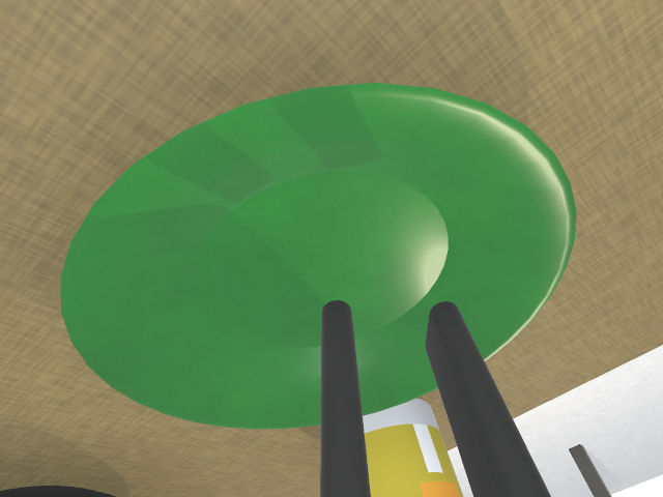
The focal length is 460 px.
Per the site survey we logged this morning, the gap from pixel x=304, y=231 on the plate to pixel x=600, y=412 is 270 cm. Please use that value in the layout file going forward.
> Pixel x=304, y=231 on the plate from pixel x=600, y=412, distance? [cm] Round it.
Based on your figure, 270 cm.
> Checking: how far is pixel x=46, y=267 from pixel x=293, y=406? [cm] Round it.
I get 11 cm.
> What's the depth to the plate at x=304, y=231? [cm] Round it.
It's 15 cm away.
